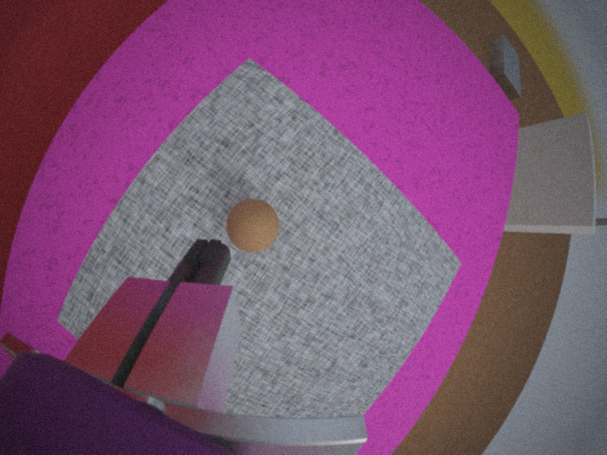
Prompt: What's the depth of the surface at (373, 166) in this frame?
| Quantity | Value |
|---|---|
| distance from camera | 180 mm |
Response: From what you told me, 180 mm.

